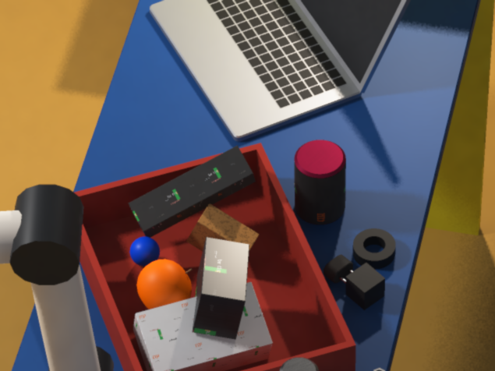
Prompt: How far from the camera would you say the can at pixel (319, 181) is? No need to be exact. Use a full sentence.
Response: The can at pixel (319, 181) is at a depth of 4.3m.

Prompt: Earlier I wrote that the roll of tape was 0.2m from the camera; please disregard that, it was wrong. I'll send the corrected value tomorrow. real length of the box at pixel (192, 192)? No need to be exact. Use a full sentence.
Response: The longest visible dimension of the box at pixel (192, 192) is 0.2m.

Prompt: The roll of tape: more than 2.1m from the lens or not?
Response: yep

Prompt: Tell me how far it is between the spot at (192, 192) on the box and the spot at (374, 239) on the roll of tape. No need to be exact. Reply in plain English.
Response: Straight-line distance, the spot at (192, 192) on the box to the spot at (374, 239) on the roll of tape: 0.3m.

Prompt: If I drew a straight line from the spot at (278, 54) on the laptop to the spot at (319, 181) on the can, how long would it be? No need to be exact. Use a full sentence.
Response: The Euclidean distance from the spot at (278, 54) on the laptop to the spot at (319, 181) on the can measures 0.4m.

